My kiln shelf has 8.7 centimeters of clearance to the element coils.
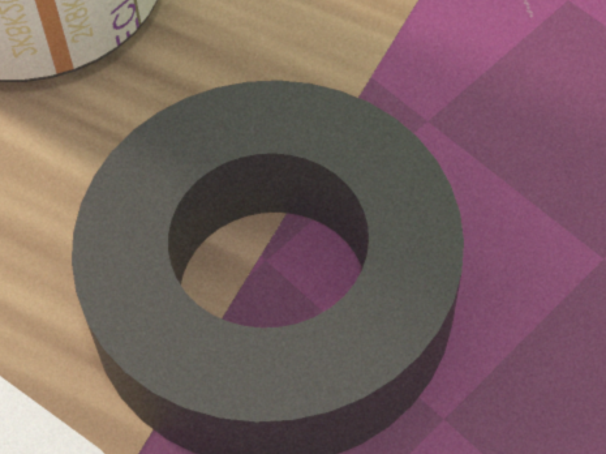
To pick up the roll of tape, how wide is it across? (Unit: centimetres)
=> 6.1
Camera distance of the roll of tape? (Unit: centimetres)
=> 21.6
